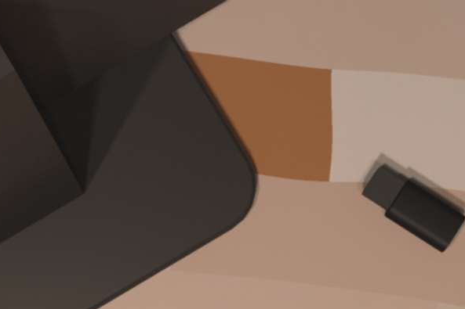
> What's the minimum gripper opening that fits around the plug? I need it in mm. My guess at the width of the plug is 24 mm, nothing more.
22
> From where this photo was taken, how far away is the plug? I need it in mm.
670
